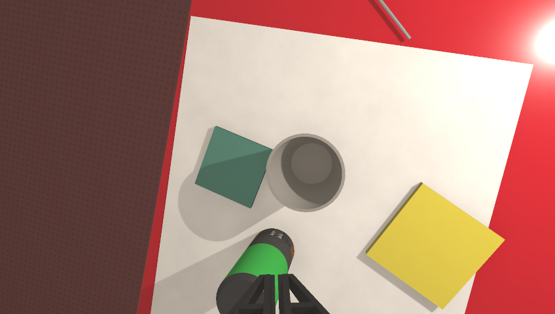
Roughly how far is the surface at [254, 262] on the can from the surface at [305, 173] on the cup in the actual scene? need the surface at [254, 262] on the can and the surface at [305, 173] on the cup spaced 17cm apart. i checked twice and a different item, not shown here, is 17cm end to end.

12.9cm

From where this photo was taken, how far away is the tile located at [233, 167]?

42.2cm

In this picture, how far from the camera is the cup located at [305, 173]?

40.9cm

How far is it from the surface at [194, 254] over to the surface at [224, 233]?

5.2cm

